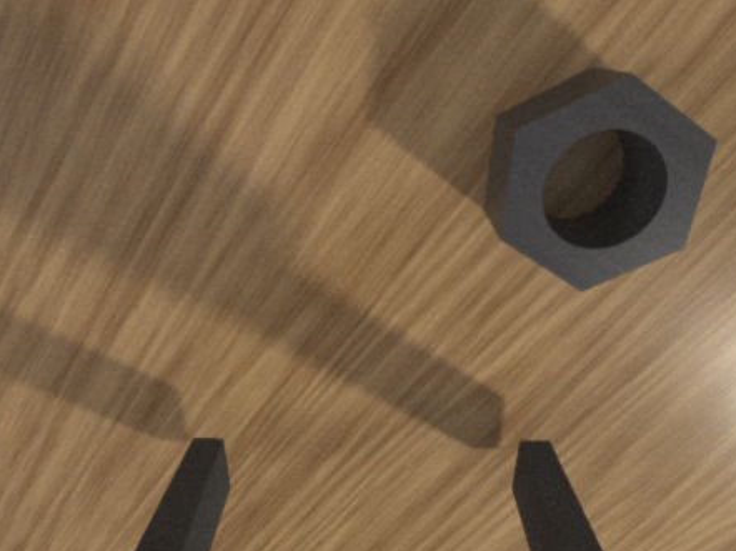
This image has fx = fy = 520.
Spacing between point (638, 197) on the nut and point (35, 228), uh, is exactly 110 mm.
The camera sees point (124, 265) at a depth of 103 mm.
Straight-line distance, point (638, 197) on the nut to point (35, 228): 110 mm.
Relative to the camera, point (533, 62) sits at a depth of 85 mm.
